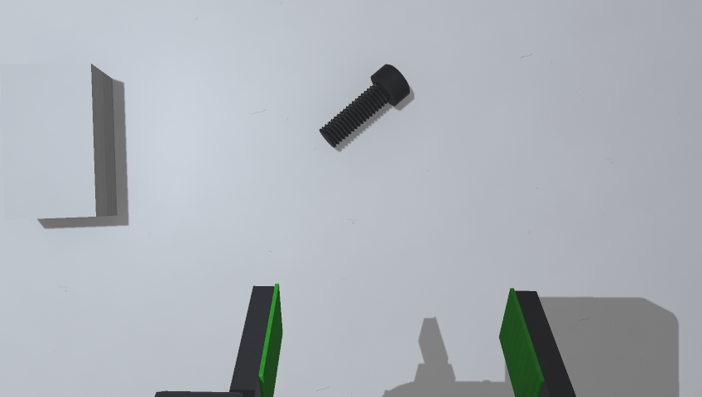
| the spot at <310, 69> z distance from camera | 370 millimetres |
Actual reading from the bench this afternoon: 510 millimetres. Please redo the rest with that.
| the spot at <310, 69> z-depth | 510 millimetres |
